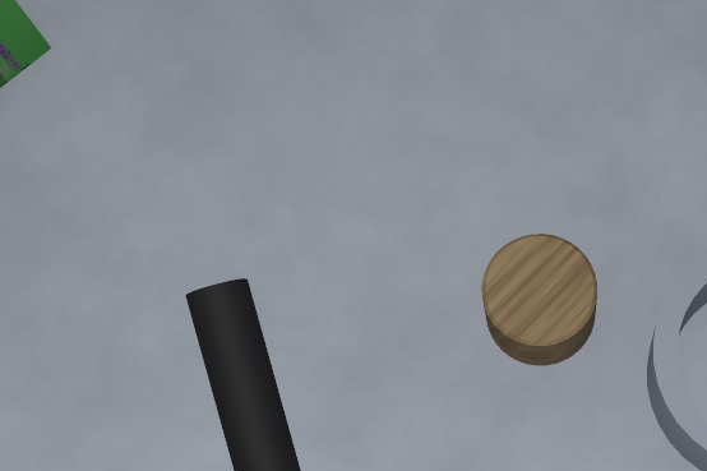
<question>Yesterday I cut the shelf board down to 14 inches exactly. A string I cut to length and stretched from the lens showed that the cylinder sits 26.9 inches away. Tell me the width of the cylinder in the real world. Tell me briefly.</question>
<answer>Width-wise, the cylinder comes in at 1.8 inches.</answer>
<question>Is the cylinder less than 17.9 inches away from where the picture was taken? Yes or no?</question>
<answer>no</answer>
